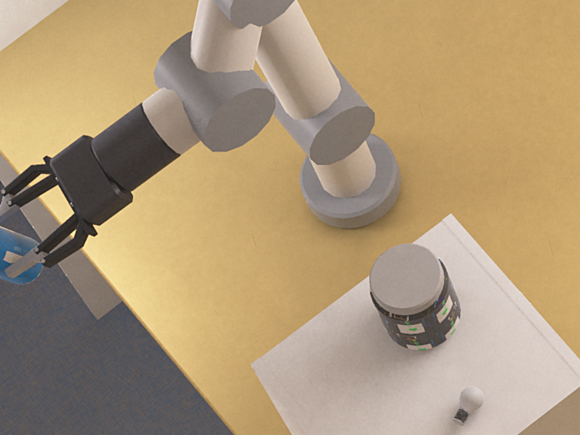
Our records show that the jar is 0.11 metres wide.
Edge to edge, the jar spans 0.11 metres.
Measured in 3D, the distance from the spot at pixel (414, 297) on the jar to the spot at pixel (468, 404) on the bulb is 0.17 metres.
